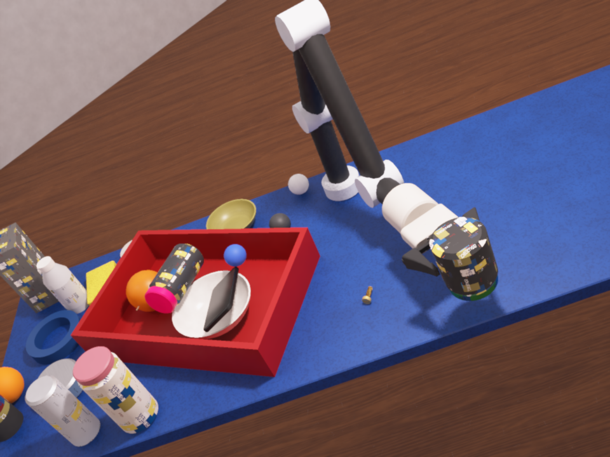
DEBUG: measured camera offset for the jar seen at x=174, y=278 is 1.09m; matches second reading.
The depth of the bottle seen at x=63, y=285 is 1.21m.
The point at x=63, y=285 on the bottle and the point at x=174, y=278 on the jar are 0.27m apart.
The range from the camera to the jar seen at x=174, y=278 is 1.09m.
